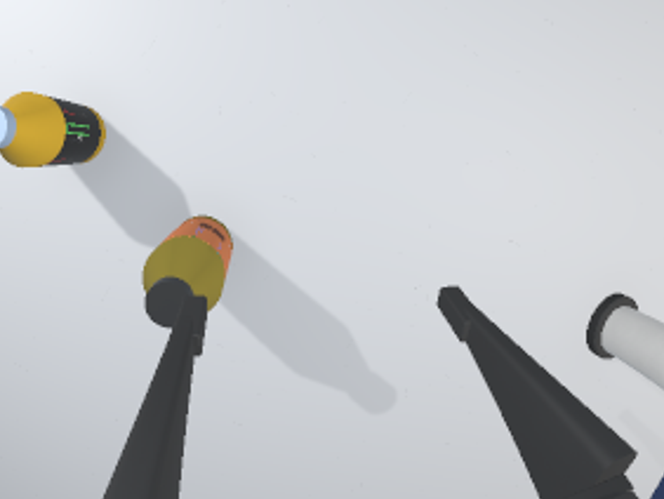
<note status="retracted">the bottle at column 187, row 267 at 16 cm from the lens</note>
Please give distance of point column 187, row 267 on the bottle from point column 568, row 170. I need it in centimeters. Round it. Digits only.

44

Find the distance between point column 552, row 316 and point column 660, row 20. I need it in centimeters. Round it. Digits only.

45

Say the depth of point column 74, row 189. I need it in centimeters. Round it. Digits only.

40

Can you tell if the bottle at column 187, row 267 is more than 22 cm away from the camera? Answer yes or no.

yes

